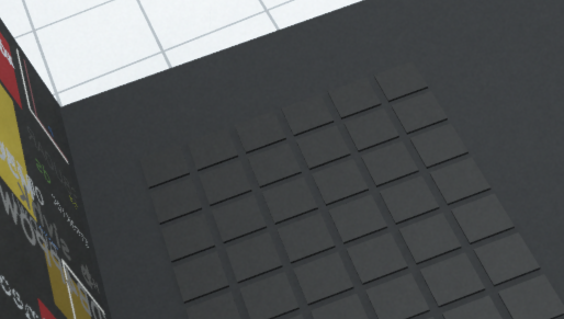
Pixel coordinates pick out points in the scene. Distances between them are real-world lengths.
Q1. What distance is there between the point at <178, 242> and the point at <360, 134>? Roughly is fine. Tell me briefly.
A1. ~3 inches

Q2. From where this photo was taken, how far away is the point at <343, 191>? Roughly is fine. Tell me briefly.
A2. Depth: 16 inches.

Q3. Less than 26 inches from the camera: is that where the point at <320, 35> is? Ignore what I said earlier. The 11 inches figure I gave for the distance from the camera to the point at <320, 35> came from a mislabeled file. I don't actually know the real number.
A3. Yes

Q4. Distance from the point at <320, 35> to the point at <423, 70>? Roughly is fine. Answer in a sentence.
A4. The distance is about 2 inches.

